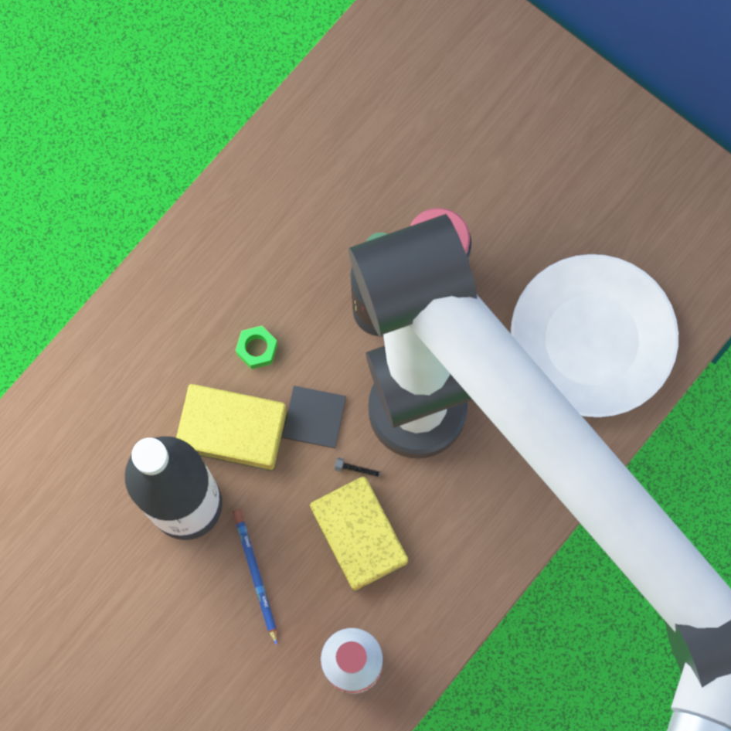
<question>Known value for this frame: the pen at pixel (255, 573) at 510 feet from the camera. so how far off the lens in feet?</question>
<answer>I think there's been a mix-up: it looks like 5.9 feet, not 510 feet.</answer>
